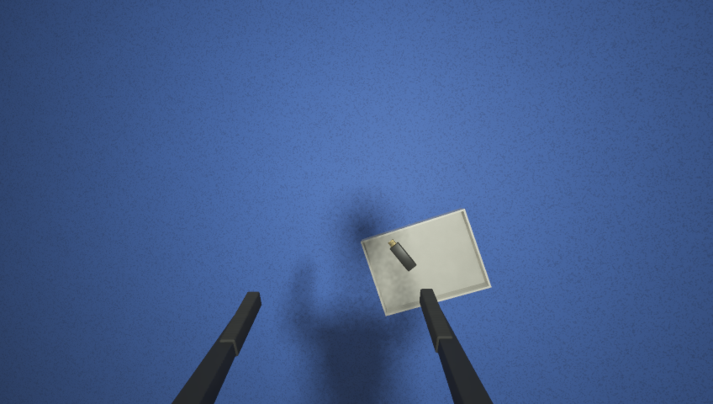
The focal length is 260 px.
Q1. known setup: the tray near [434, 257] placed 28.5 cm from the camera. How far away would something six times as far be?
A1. It works out to 171 cm.

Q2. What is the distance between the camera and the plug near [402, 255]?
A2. 28.4 cm from the camera.

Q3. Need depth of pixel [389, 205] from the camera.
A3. 29.2 cm from the camera.

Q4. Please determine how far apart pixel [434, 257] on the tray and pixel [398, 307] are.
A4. 6.7 cm

